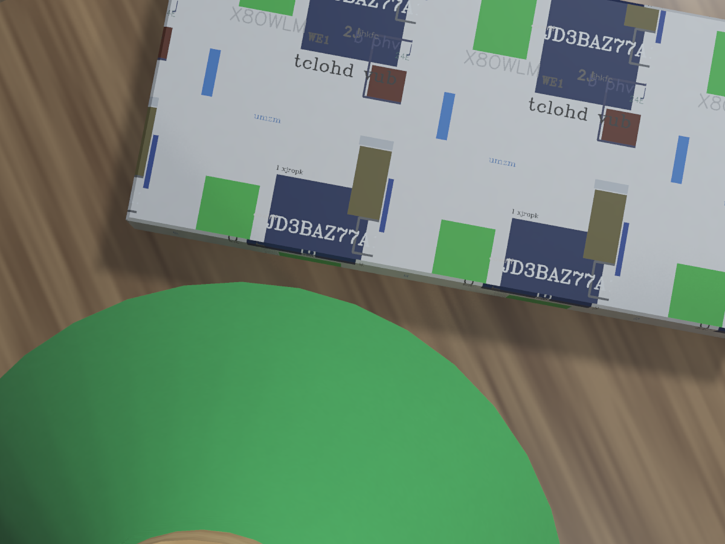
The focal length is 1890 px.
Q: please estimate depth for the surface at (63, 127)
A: Around 48.5cm.
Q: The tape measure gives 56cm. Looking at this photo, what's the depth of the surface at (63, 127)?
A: 56cm.
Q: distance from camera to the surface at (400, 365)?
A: Around 27.7cm.
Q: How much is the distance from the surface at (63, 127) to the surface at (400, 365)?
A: Around 30.4cm.
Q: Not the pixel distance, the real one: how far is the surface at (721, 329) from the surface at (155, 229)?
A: Around 16.4cm.
